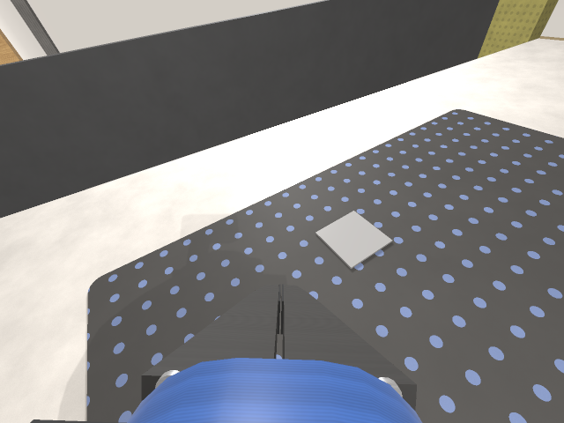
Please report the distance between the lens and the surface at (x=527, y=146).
approx. 15.2 inches
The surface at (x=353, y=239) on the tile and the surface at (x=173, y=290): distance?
approx. 8.4 inches
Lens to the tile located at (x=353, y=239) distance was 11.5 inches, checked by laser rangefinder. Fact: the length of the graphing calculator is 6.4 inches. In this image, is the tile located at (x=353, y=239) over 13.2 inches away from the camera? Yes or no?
no
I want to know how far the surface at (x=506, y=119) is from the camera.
approx. 18 inches
